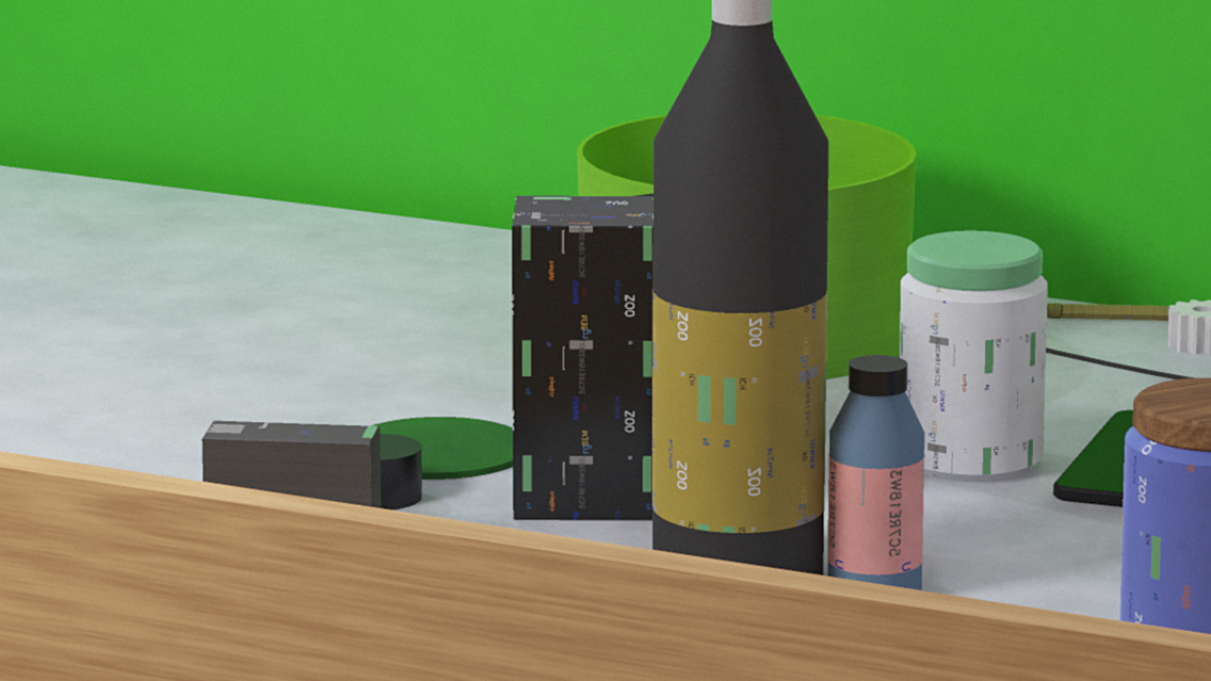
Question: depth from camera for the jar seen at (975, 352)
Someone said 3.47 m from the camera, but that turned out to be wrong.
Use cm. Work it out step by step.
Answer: True span: about 7.9 cm
Edge pixels: (900, 354), (1045, 358)
Span in the image = sqrt((1045 - 900)^2 + (358 - 354)^2) = 145 px
Focal length: about 5180 px
Depth = focal length * true span / span in the image = 5180 * 7.9 / 145 = 282.2 cm
